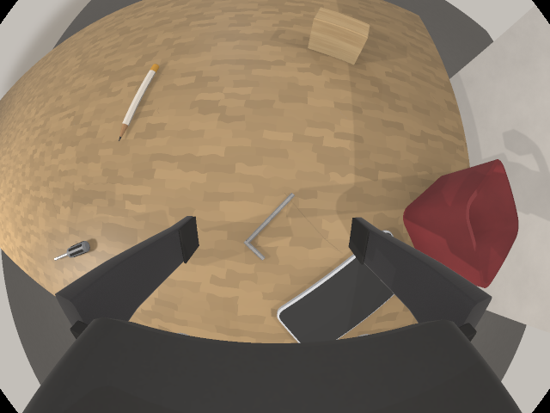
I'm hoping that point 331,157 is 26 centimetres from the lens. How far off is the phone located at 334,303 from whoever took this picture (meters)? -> 0.178
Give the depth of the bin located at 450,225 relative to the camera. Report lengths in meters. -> 0.122
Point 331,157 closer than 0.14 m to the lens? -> nope
